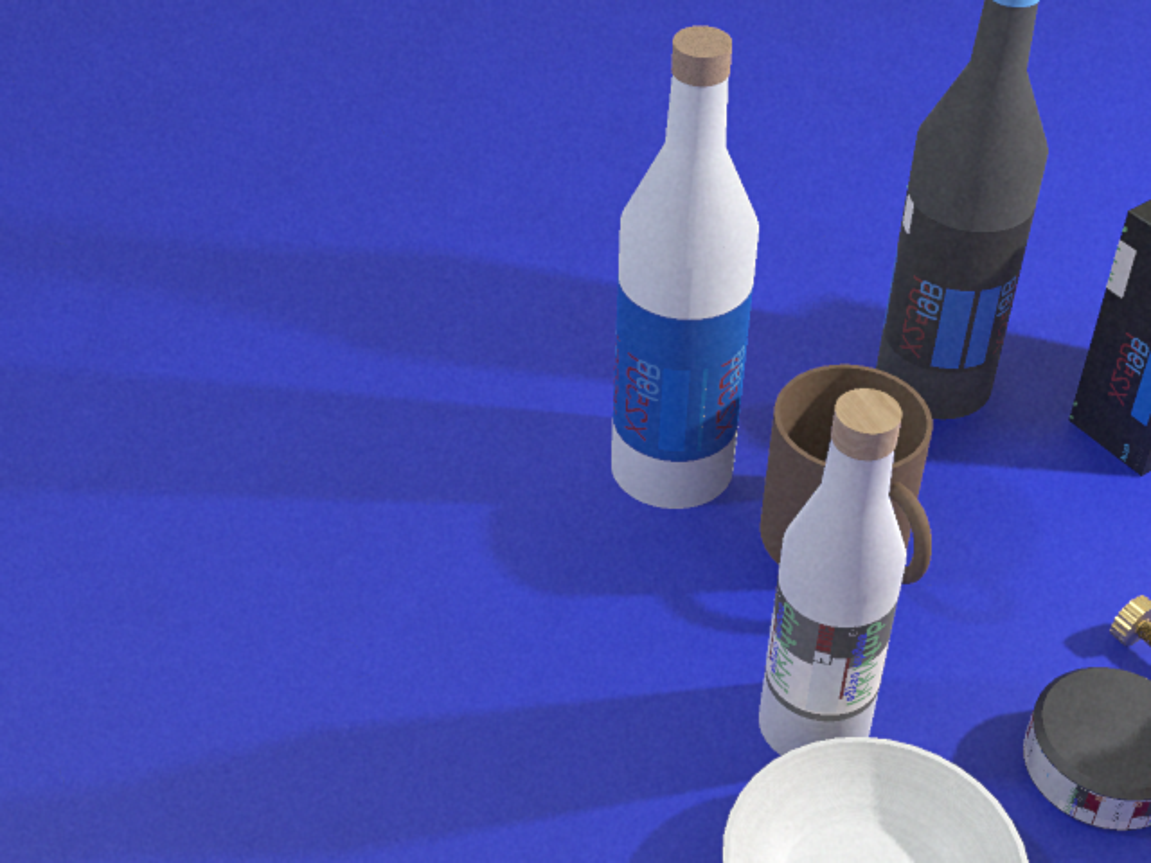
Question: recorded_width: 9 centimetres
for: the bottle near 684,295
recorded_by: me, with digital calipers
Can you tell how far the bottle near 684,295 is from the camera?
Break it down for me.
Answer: True size = 9.0 cm (your figure)
Opposite edges: (619, 262), (752, 271)
Size in the image = √((752 - 619)² + (271 - 262)²) = 133 px
Focal length ≈ 1780 px
Depth = focal length × true size / size in the image = 1780 × 9.0 / 133 = 120.5 cm
